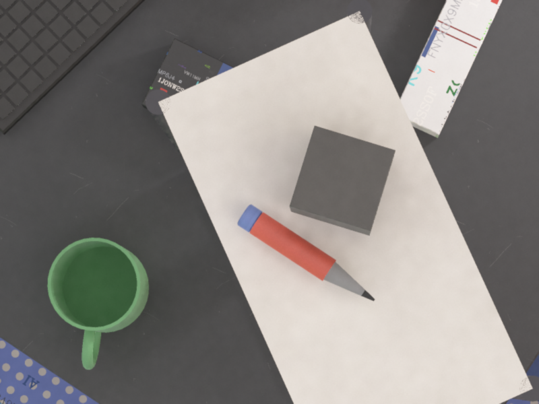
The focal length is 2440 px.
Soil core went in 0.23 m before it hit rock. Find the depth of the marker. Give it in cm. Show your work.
Real span ~ 11.2 cm
Edge pixels: (242, 213), (374, 300)
Span in the image = sqrt((374 - 242)**2 + (300 - 213)**2) = 158 px
Depth = focal length * real span / span in the image = 2440 * 11.2 / 158 = 173.0 cm
